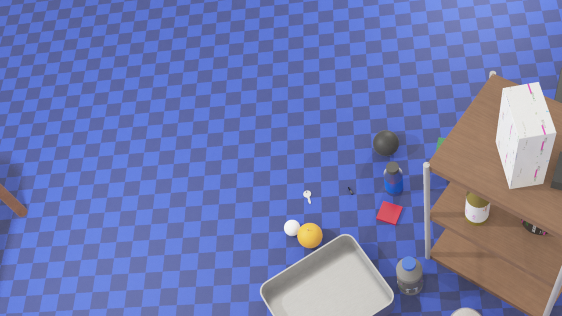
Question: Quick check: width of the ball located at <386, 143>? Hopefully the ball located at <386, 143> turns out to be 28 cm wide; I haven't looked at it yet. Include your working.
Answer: Distance from the camera ≈ 183.8 cm
Endpoints: (372, 143), (398, 143)
Span in the image = 398 - 372 = 26 px
Focal length ≈ 730 px
True span = distance from the camera * span in the image / focal length = 183.8 * 26 / 730 = 6.5 cm
